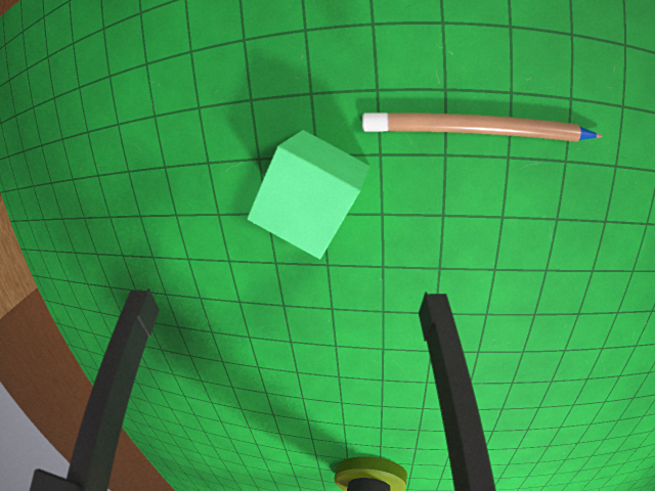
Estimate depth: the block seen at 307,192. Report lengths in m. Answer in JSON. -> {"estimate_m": 0.181}
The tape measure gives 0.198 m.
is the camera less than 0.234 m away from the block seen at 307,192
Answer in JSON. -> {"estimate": true}
